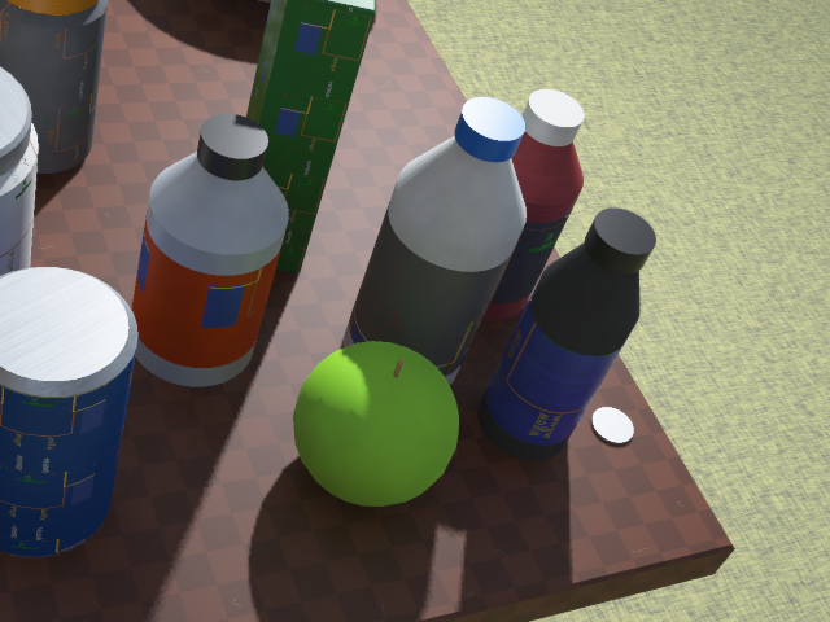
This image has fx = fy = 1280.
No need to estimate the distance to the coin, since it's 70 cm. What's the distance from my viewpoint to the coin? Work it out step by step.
Depth = 70.0 cm (as stated)
There's nothing to calculate: the depth is 70.0 cm.
